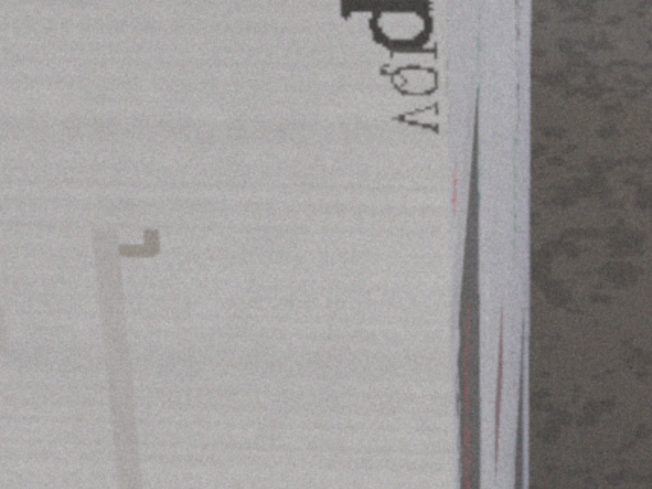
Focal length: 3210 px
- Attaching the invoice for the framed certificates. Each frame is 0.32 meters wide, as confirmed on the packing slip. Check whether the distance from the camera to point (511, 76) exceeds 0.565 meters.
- Nope
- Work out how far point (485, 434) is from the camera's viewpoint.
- 0.333 meters
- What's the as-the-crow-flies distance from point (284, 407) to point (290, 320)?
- 0.009 meters
